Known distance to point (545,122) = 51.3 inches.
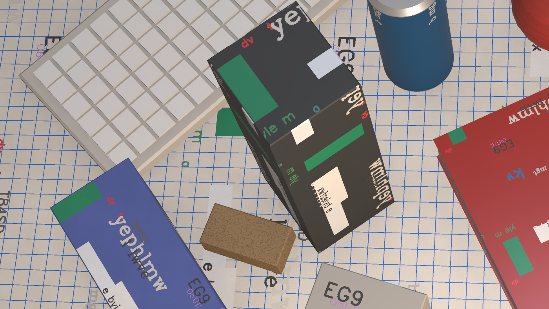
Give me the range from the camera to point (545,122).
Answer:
51.3 inches
